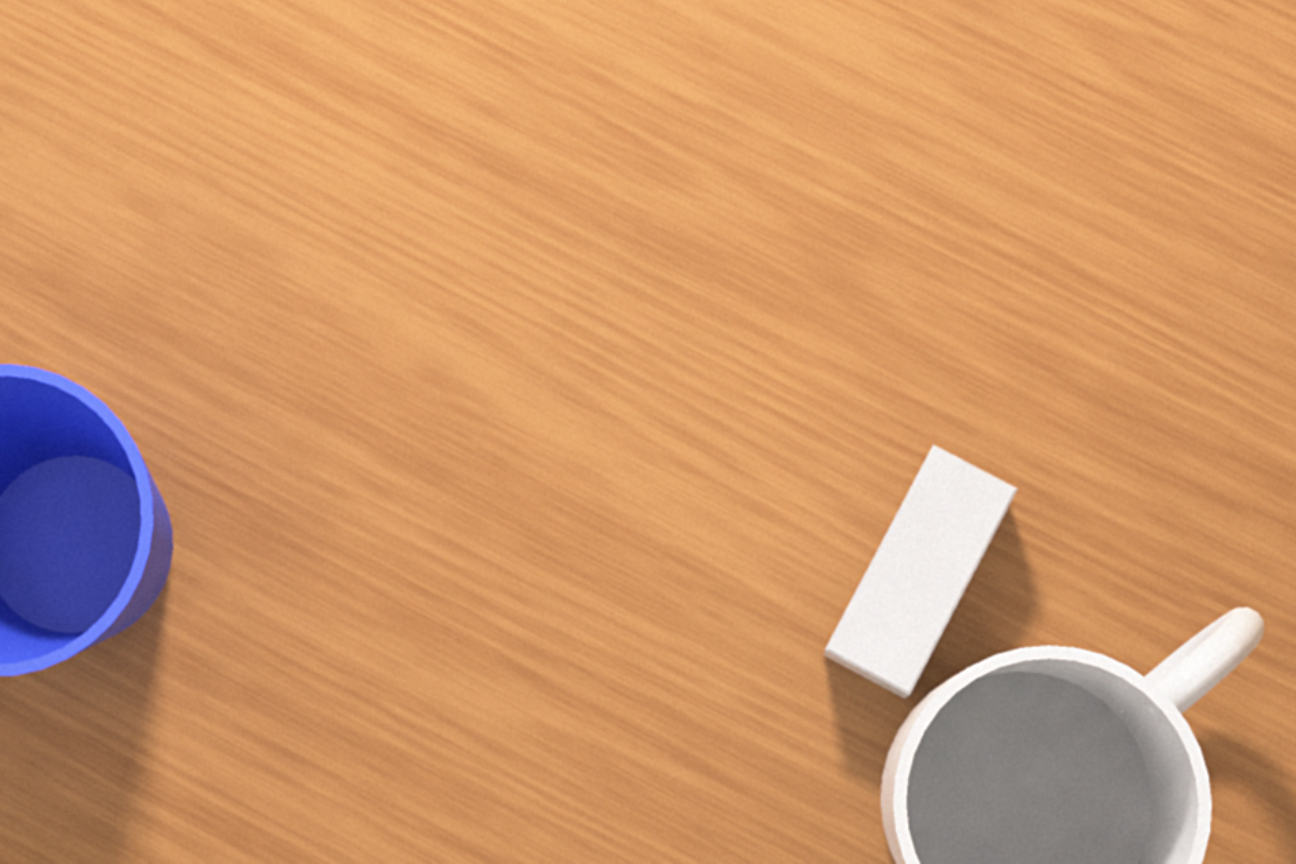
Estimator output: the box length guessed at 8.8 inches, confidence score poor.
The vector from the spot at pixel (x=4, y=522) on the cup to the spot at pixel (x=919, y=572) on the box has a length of 10.2 inches.
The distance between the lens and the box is 36.7 inches.
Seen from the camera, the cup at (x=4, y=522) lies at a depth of 38.9 inches.
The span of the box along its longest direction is 2.5 inches.
